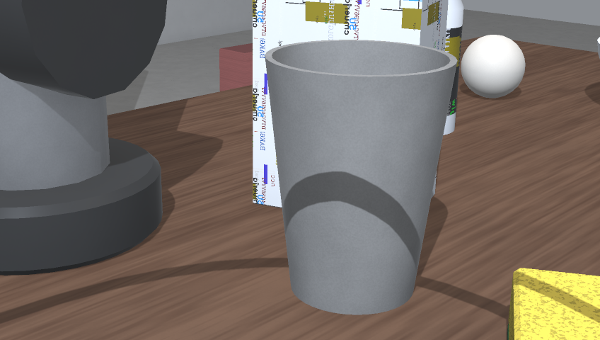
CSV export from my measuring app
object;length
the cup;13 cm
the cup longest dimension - 13 cm
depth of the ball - 74 cm
